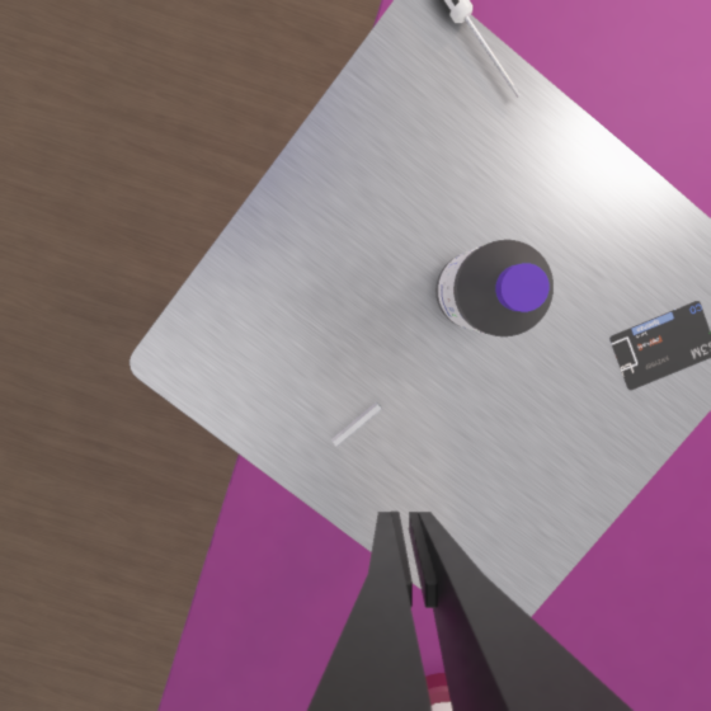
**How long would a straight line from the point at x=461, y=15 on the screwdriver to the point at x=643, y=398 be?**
0.365 m.

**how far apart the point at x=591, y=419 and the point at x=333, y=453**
0.238 m.

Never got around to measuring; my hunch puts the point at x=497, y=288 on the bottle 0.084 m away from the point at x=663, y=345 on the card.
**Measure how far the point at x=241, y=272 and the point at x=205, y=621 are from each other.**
0.332 m.

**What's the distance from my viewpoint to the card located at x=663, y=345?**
0.474 m.

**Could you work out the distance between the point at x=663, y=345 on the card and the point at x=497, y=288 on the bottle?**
0.232 m.

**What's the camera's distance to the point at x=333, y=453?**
0.484 m.

